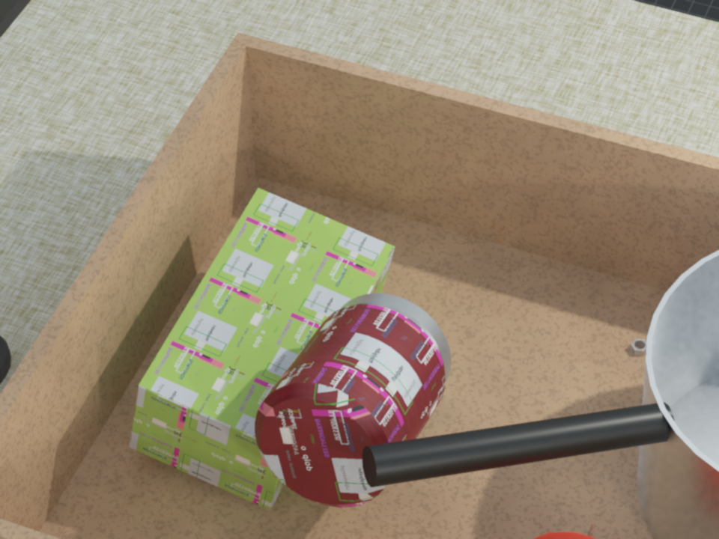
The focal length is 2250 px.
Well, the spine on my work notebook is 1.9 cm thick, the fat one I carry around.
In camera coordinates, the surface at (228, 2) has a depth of 162.8 cm.
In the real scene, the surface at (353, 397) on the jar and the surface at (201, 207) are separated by 27 cm, point to point.
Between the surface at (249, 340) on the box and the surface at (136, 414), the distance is 7.8 cm.
